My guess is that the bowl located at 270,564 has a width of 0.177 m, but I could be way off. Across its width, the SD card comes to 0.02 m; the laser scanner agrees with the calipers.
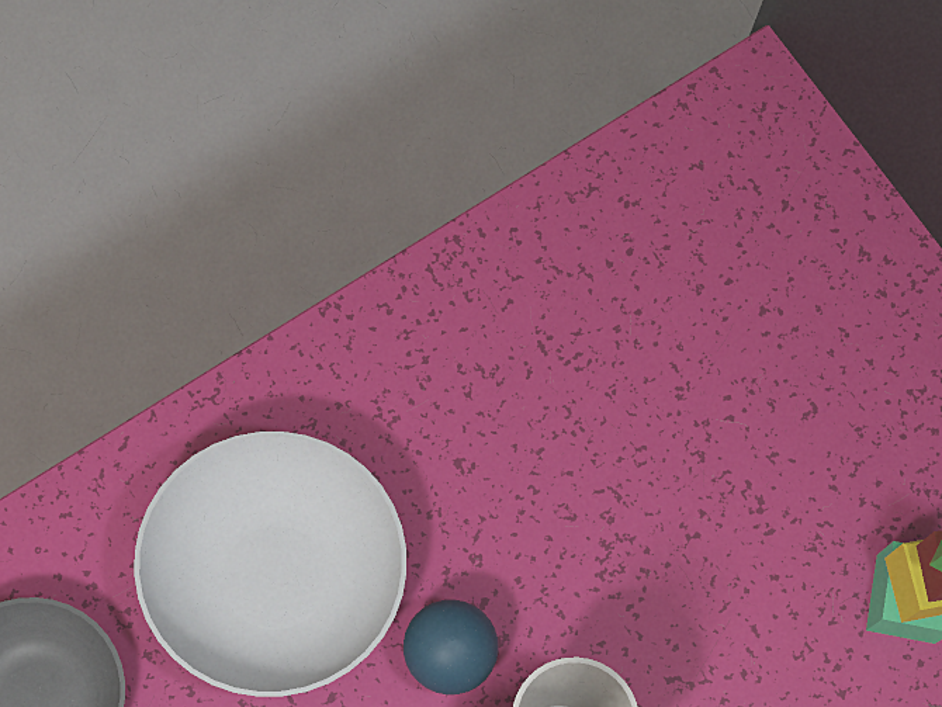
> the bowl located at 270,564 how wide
I'd estimate 0.159 m.
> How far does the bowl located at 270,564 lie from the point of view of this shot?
Around 1.058 m.
